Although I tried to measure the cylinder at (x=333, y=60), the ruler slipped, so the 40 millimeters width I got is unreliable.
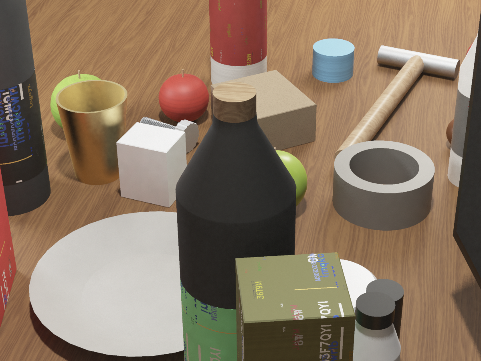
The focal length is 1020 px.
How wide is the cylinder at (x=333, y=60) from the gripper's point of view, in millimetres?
55

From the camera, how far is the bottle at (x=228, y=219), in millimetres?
705

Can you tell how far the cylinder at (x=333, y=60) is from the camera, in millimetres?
1369

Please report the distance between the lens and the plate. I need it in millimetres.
1013

